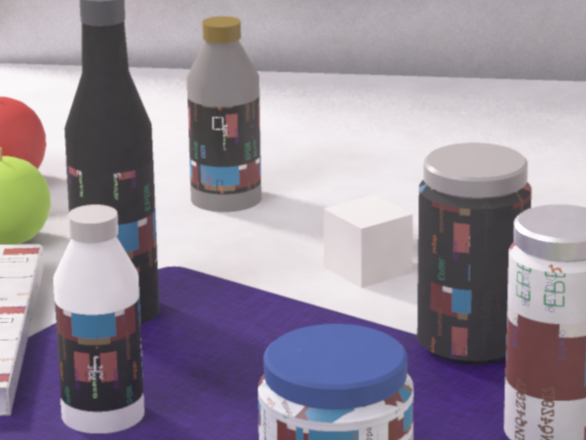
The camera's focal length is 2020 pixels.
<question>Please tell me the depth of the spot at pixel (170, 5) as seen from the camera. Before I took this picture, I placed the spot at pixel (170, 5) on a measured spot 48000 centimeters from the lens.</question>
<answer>That 48000 centimeters doesn't fit this picture. I'd estimate 191.2 centimeters.</answer>
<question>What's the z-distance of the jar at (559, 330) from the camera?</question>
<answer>118.8 centimeters.</answer>
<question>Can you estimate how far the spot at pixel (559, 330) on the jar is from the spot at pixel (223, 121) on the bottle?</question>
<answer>45.8 centimeters.</answer>
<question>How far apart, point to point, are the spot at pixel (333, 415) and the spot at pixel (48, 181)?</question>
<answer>64.9 centimeters.</answer>
